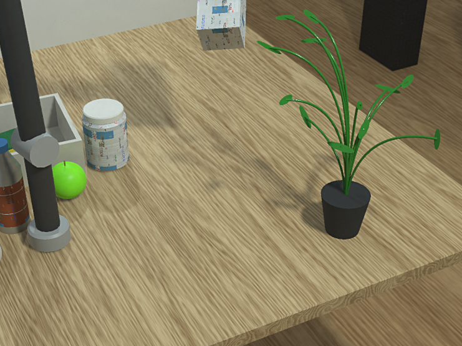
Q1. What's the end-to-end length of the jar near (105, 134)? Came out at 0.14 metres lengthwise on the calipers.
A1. 0.14 metres.

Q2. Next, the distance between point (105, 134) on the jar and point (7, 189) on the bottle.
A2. 0.24 metres.

